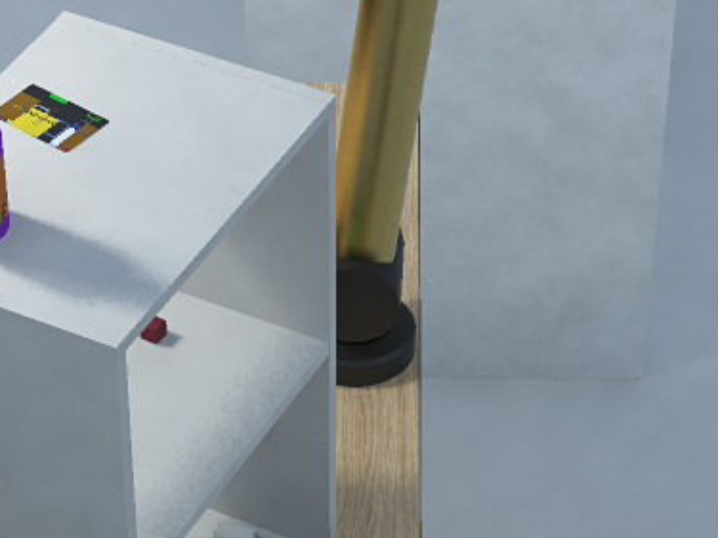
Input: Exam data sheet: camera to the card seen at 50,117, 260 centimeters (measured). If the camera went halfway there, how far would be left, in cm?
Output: That comes to 130 cm.
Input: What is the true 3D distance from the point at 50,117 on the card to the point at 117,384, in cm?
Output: Taking depth into account, the point at 50,117 on the card and the point at 117,384 are 31 cm apart.
